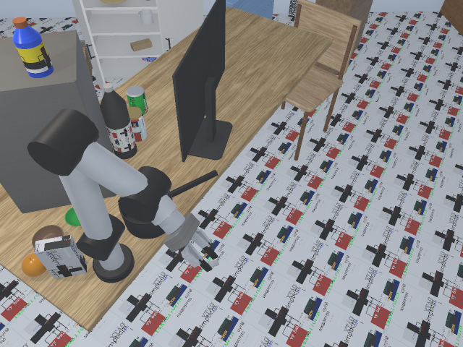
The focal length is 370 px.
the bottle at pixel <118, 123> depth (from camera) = 1.3 m
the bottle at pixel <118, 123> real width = 0.08 m
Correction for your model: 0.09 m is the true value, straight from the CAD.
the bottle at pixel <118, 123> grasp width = 0.09 m
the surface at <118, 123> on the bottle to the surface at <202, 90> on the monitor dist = 0.34 m
